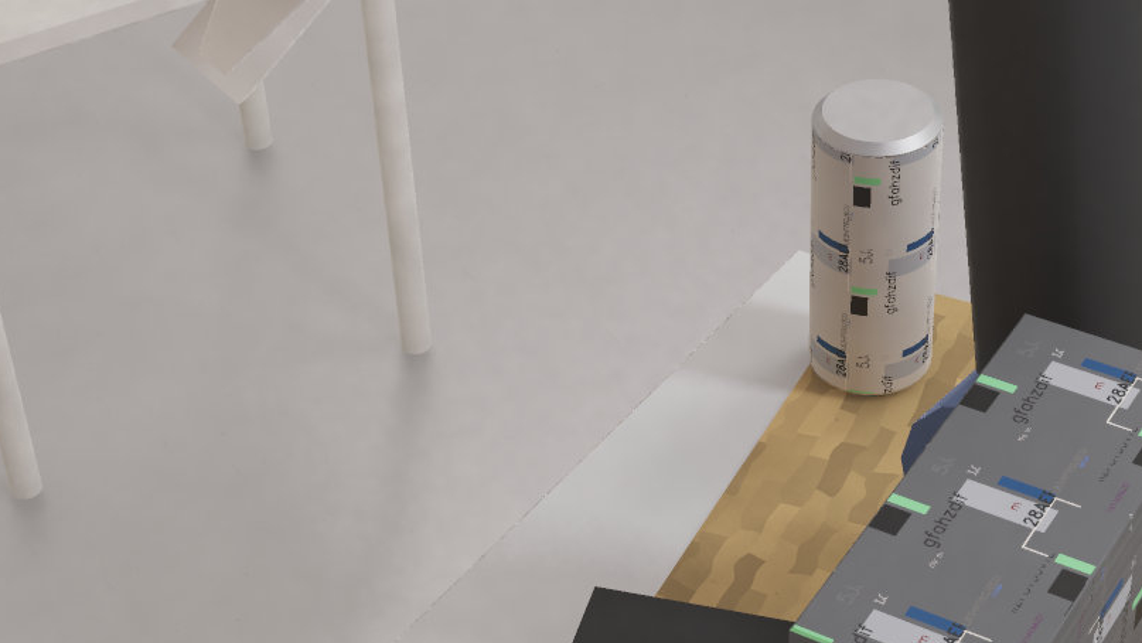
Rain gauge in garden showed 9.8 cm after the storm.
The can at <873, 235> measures 5.2 cm across.
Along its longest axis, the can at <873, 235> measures 13.9 cm.
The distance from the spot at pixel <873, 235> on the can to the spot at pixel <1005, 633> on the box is 36.5 cm.
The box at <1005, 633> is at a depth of 72.5 cm.
